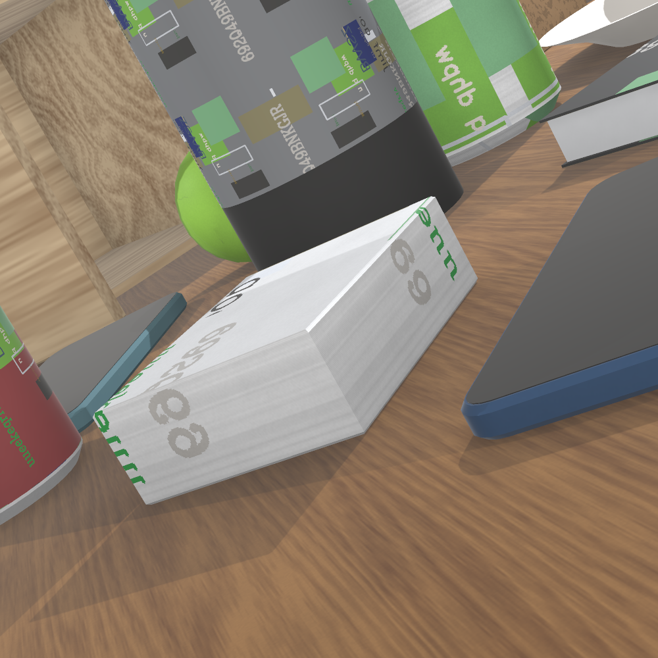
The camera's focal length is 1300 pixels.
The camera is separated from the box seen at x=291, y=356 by 30 cm.
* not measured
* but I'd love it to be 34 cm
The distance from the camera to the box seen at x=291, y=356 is 30 cm.
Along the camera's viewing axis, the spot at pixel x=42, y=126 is 98 cm out.
